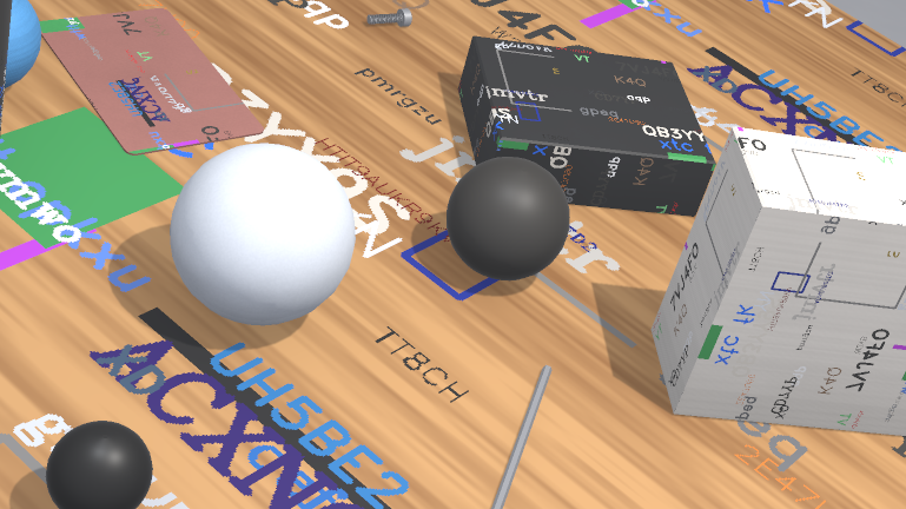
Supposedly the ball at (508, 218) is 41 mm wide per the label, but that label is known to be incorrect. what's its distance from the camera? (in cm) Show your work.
Actual size ~ 4.1 cm
Endpoints: (447, 218), (569, 218)
Size in pixels = 569 - 447 = 122 px
Focal length ~ 1610 px
Depth = focal length * actual size / size in pixels = 1610 * 4.1 / 122 = 54.1 cm
